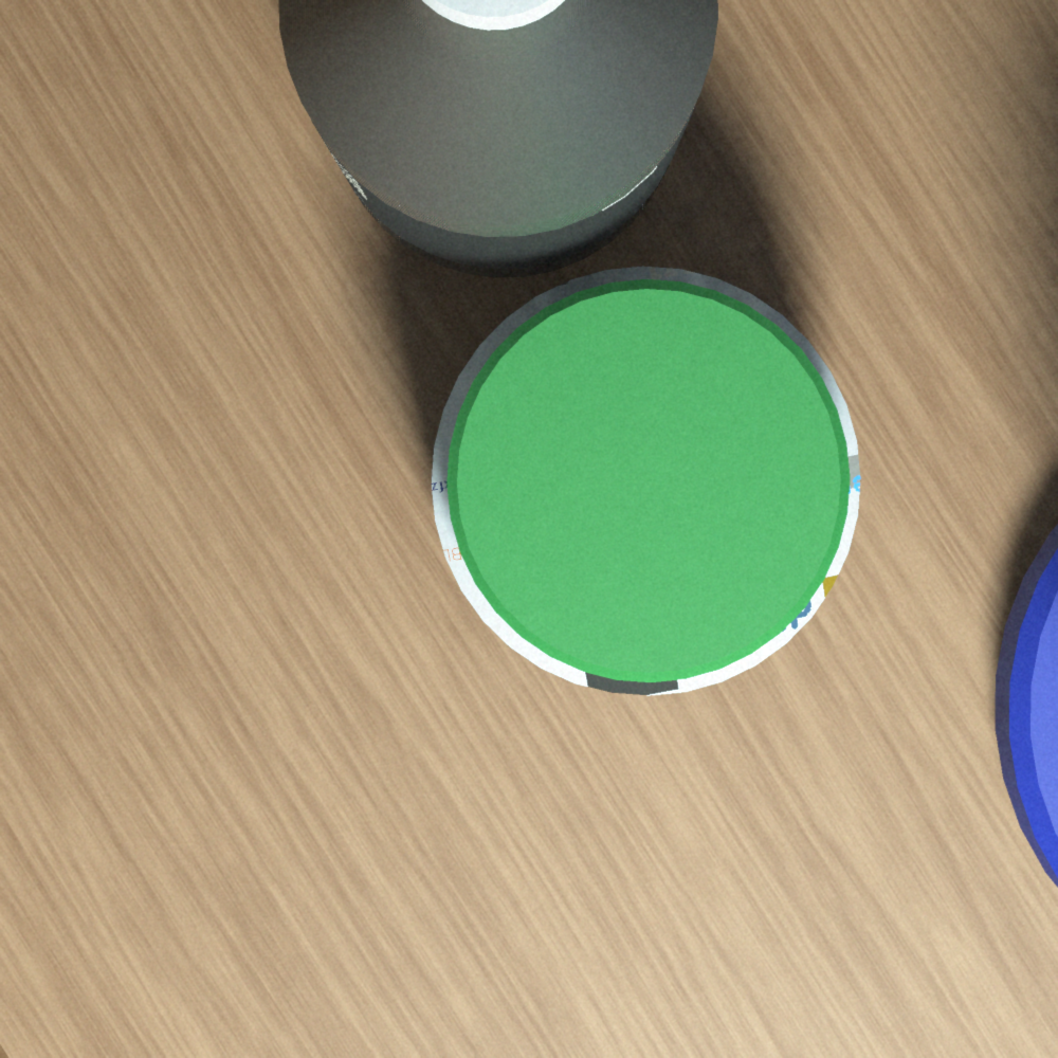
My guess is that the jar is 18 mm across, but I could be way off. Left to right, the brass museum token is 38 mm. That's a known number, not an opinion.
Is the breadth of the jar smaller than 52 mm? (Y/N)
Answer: N
